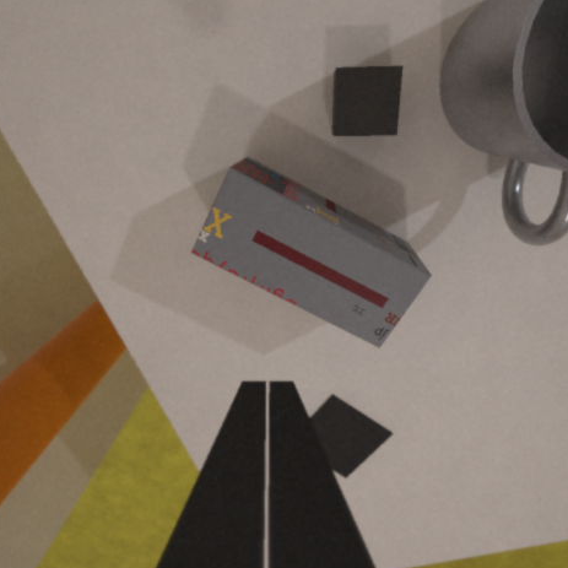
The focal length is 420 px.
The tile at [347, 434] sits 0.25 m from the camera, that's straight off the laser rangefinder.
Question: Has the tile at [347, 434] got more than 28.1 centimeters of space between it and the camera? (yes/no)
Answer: No.

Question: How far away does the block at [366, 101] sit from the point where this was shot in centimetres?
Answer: ~16.2 centimeters.

